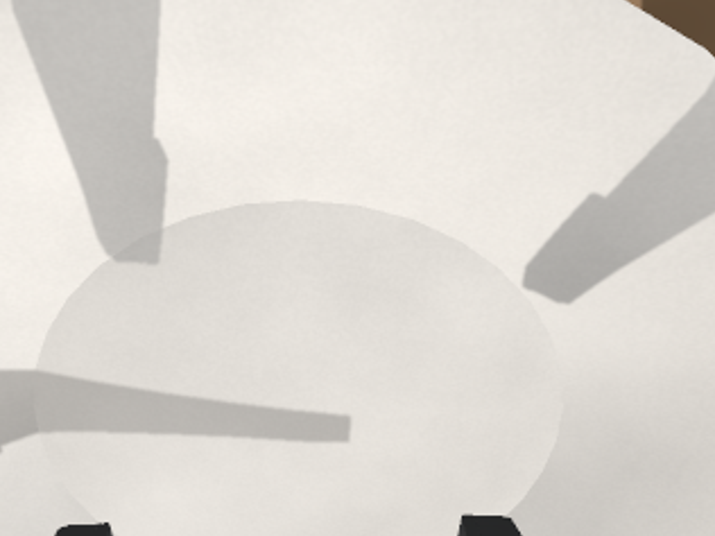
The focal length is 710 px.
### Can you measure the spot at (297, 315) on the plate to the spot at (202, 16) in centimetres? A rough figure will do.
5 centimetres

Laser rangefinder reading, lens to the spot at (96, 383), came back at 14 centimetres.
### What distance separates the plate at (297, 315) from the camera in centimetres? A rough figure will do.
13 centimetres

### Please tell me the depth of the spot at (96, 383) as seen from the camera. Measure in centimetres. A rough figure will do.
14 centimetres

